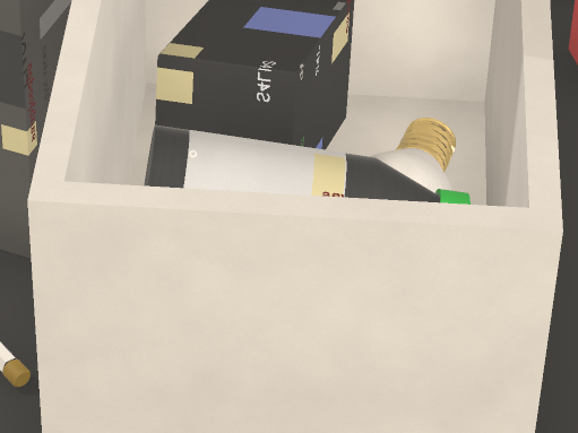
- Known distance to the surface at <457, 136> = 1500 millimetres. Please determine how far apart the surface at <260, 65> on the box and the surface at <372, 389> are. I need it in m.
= 0.232
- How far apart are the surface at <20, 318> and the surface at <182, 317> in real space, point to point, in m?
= 0.237
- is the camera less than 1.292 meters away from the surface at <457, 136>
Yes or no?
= no
